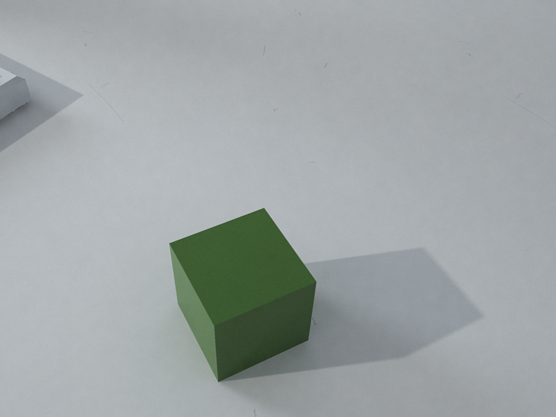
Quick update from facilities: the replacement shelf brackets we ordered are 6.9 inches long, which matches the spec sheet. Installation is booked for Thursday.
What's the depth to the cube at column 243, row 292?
6.4 inches
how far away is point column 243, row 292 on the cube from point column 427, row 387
2.4 inches
